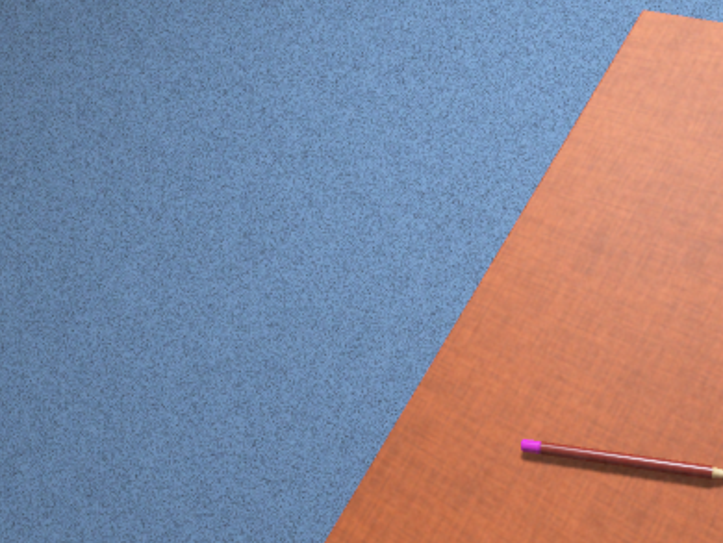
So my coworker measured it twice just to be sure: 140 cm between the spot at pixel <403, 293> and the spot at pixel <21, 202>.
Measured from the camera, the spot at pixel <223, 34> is 228 cm away.
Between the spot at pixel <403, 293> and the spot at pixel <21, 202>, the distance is 140 cm.
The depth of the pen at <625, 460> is 40 cm.
